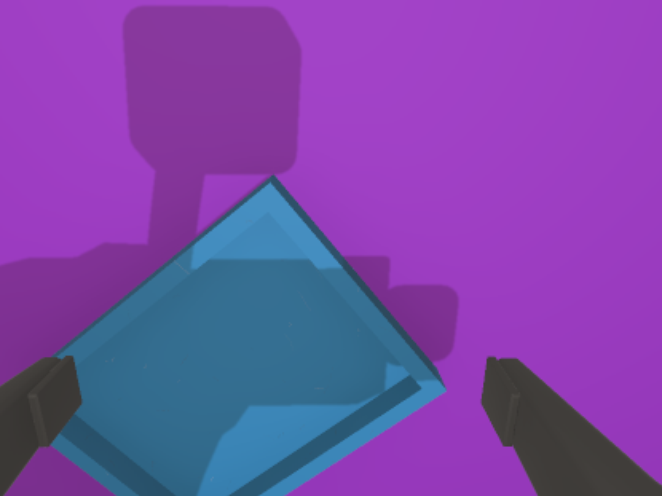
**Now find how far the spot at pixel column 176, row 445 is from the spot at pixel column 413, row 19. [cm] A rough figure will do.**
Approximately 18 cm

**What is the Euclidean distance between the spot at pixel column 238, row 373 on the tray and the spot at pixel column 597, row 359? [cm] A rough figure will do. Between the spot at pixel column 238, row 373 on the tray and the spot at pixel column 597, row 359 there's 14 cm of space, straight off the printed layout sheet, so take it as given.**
14 cm

